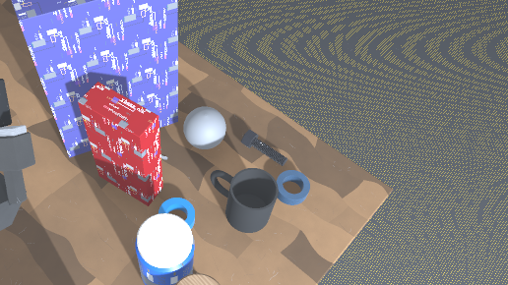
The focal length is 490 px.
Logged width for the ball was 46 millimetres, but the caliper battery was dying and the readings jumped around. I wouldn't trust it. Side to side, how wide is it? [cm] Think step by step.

Depth: about 74.9 cm
Edges: (190, 142), (219, 113)
Size in the image = sqrt((219 - 190)^2 + (142 - 113)^2) = 41 px
True size = depth * size in the image / focal length = 74.9 * 41 / 490 = 6.3 cm
